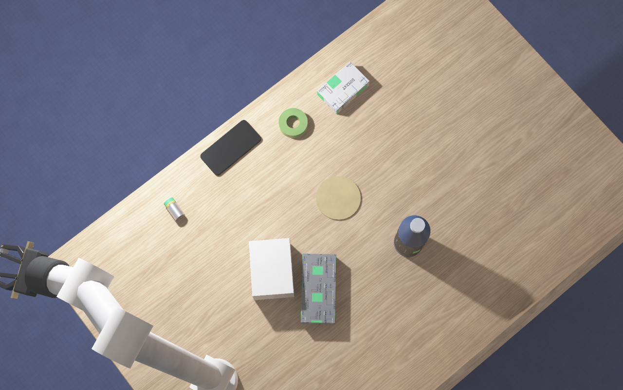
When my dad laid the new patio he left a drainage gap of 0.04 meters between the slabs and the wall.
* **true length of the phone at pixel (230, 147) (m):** 0.14
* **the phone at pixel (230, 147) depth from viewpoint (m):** 2.11
